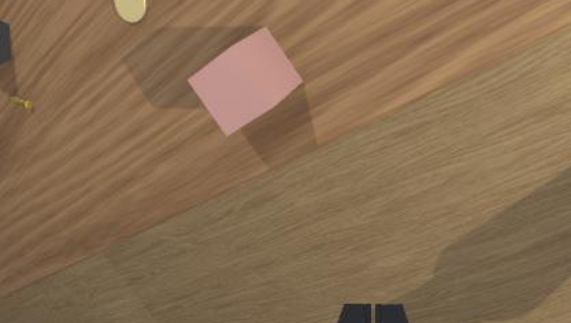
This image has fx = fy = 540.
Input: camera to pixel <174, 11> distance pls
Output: about 27 centimeters
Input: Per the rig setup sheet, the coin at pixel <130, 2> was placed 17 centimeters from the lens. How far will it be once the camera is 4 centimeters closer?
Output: 13 centimeters
